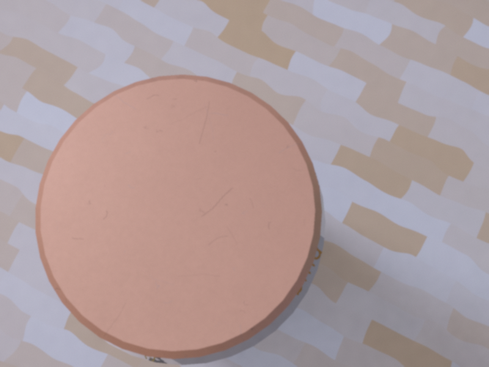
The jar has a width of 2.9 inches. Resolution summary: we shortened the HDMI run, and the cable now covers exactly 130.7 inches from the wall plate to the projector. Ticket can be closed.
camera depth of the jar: 5.5 inches.
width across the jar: 2.9 inches.
